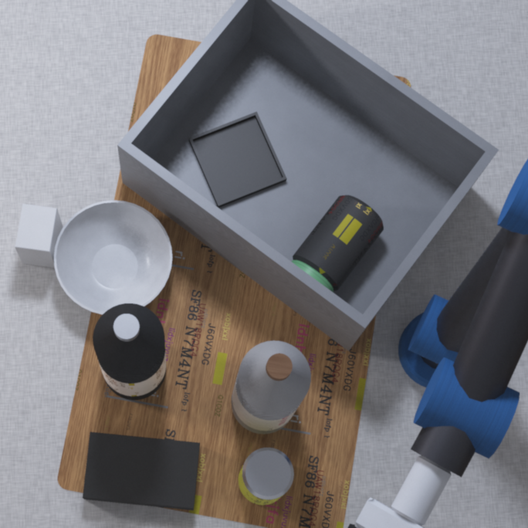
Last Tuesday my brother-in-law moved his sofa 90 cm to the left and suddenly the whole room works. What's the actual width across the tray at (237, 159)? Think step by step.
Distance from the camera ≈ 194.8 cm
Edge pixels: (203, 174), (271, 144)
Apparent span = sqrt((271 - 203)^2 + (174 - 144)^2) = 74 px
Focal length ≈ 1360 px
Real span = distance from the camera * apparent span / focal length = 194.8 * 74 / 1360 = 10.6 cm
